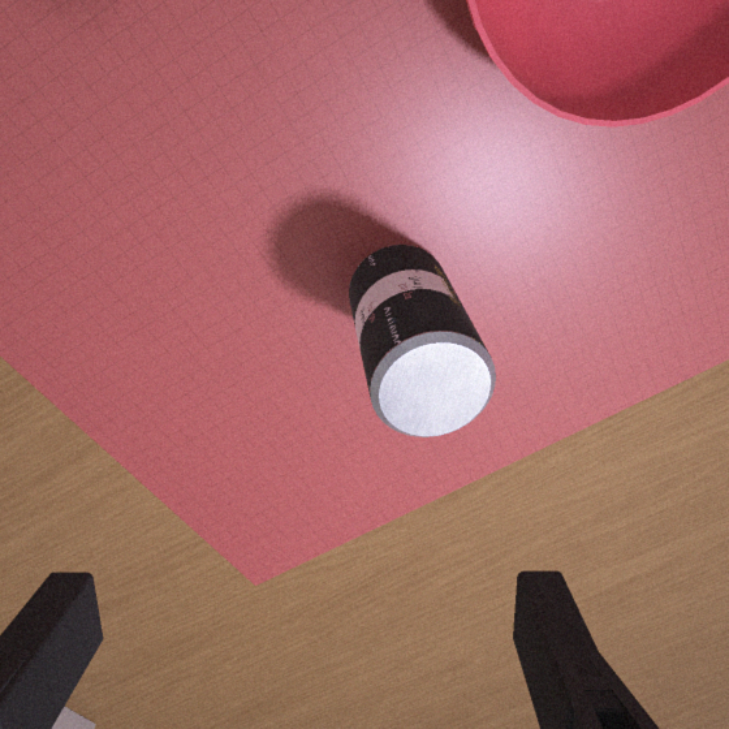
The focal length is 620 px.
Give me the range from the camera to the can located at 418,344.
The camera is 29.9 centimeters from the can located at 418,344.
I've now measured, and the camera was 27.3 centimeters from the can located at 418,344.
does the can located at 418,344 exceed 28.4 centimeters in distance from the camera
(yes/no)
no
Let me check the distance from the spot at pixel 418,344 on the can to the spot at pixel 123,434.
It comes to 24.2 centimeters.
